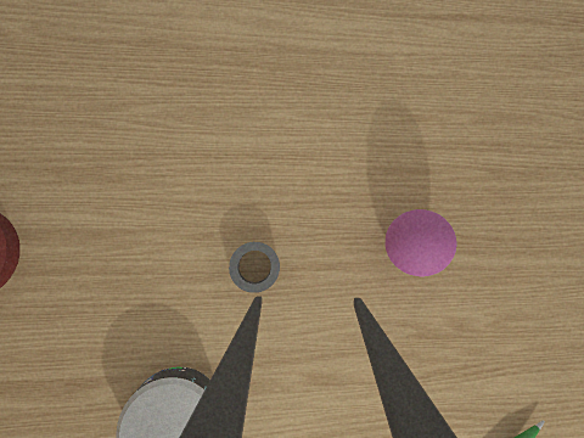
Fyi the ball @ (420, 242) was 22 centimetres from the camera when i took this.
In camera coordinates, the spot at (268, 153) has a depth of 26.4 centimetres.
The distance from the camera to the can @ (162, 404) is 21.5 centimetres.
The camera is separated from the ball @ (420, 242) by 22 centimetres.
